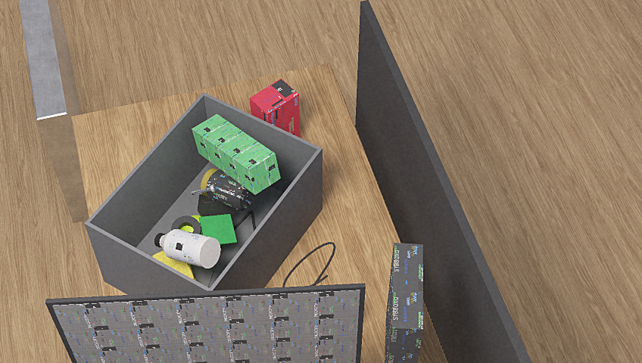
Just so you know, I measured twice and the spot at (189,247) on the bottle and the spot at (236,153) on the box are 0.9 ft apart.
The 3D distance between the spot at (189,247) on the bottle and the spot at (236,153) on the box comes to 0.9 ft.
